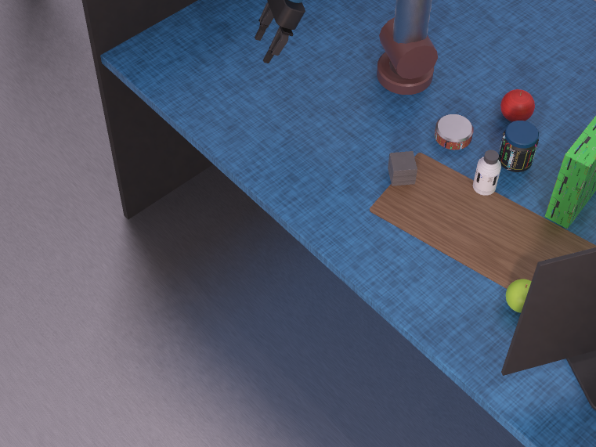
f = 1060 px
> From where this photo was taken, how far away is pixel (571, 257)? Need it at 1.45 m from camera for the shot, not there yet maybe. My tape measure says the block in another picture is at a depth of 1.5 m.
That's 1.65 m.
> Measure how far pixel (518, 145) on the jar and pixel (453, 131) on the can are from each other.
The distance is about 0.16 m.
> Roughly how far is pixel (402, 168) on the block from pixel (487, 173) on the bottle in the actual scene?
Estimated: 0.18 m.
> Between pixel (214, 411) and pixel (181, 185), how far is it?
Around 0.75 m.
